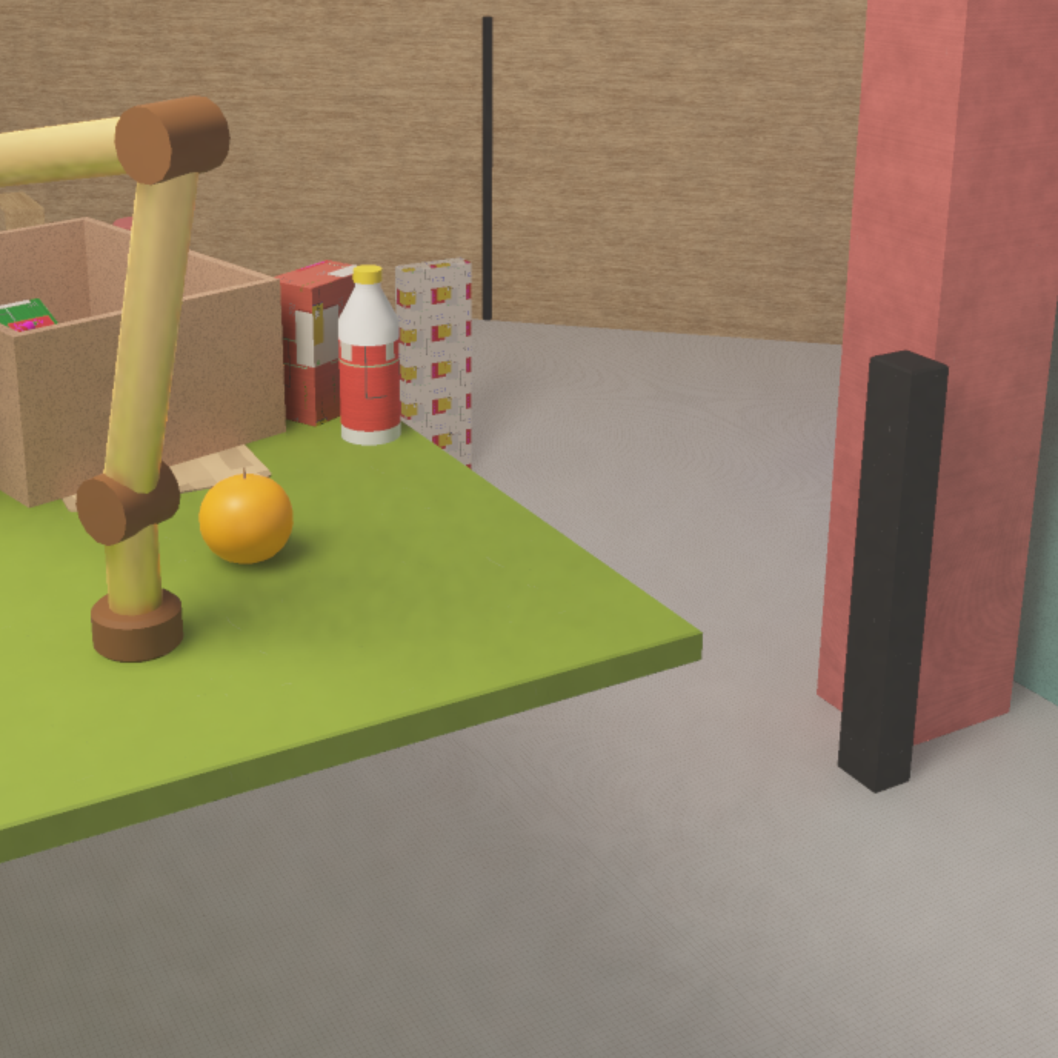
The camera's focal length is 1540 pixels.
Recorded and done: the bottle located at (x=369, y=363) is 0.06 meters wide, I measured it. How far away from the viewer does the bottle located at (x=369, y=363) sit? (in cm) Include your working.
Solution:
Real size = 6.0 cm (your figure)
Endpoints: (339, 354), (399, 354)
Size in pixels = 399 - 339 = 60 px
Depth = focal length × real size / size in pixels = 1540 × 6.0 / 60 = 154.0 cm
